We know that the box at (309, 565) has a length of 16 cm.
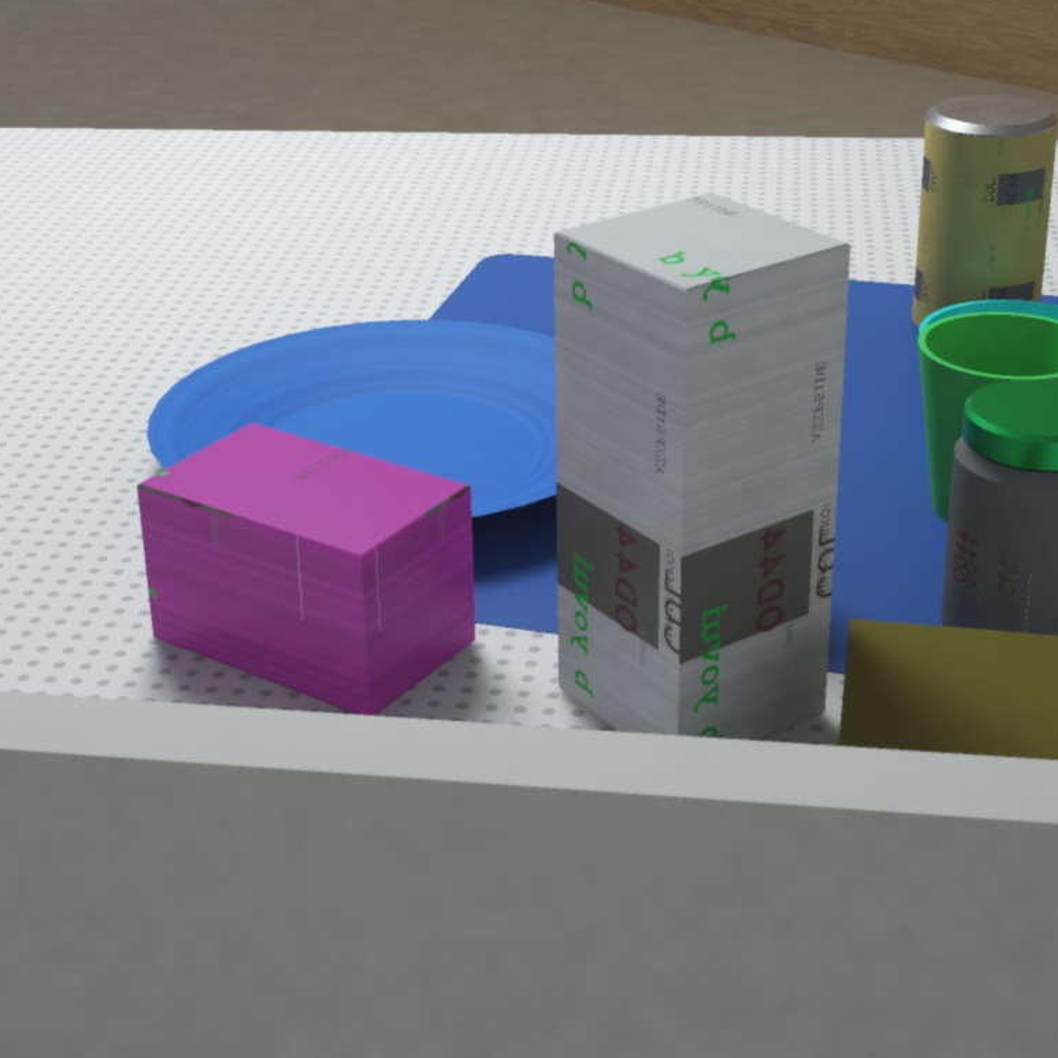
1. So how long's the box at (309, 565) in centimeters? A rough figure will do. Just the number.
16
